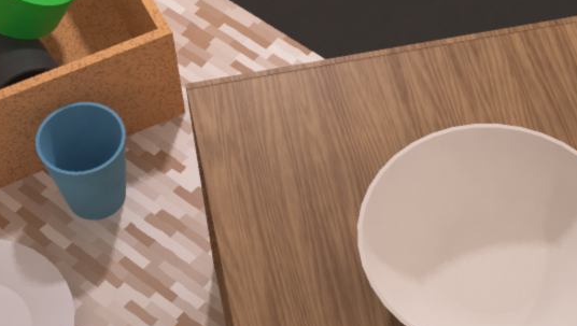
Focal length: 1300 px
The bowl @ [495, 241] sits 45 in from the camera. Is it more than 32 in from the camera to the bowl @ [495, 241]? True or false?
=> True.
